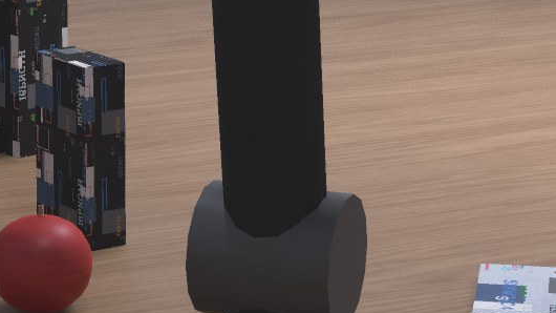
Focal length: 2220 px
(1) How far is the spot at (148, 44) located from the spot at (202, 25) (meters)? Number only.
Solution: 0.14
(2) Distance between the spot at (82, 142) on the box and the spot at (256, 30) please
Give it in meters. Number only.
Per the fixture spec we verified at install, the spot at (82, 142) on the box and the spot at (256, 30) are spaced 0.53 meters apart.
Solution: 0.53
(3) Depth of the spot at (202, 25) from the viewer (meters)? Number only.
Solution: 2.95
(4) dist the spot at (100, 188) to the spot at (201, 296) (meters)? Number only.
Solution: 0.45
